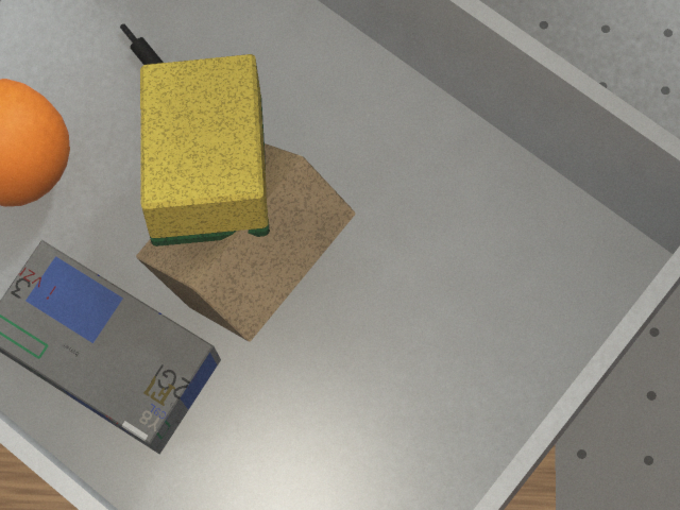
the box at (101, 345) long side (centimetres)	11
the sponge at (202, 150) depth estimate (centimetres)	77
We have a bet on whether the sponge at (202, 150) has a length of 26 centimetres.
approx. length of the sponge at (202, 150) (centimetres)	9
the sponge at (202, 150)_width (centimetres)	6
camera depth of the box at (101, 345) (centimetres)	81
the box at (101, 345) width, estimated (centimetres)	6
